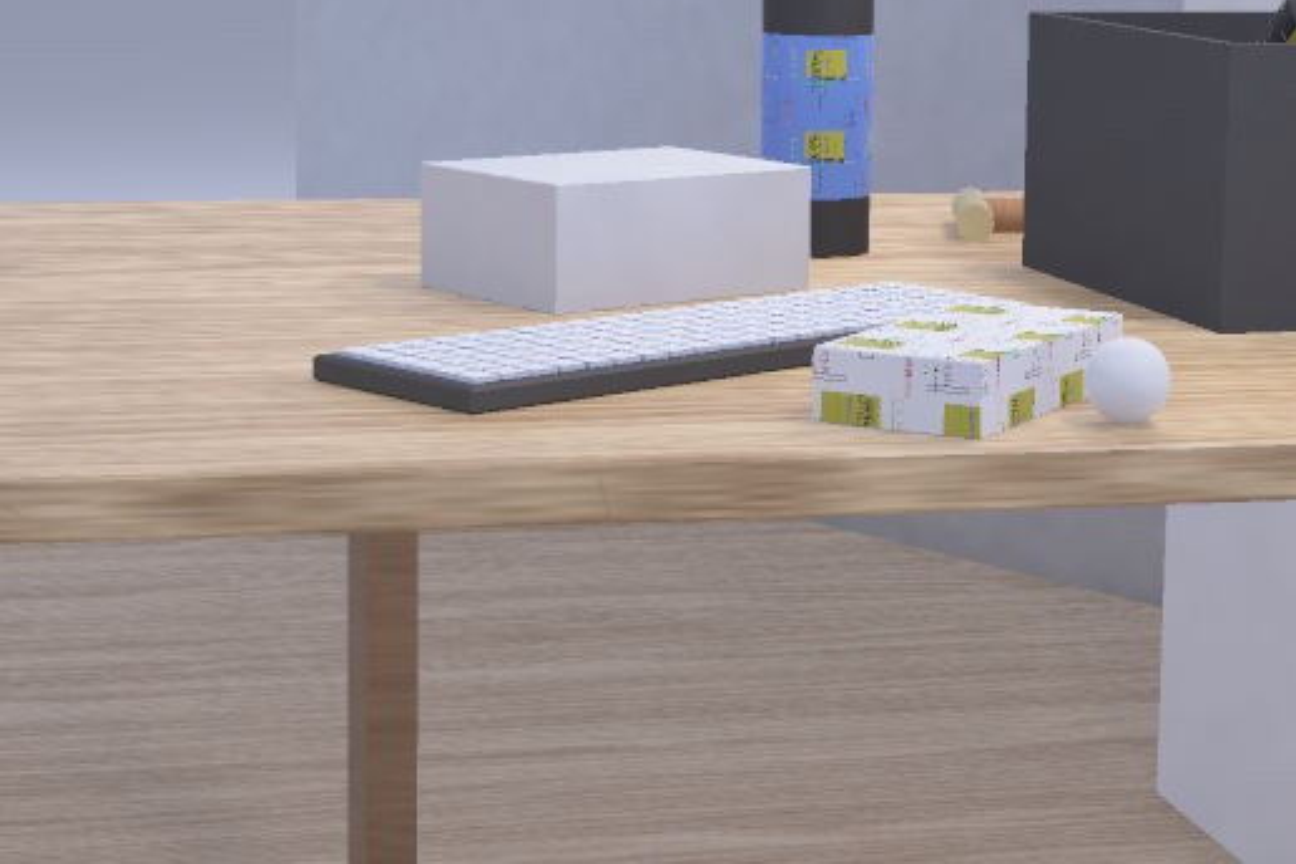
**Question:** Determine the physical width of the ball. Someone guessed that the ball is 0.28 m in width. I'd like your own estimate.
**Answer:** Around 0.04 m, I'd say.

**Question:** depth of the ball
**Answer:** 1.63 m.

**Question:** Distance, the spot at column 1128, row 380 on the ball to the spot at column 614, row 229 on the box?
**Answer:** Around 0.46 m.

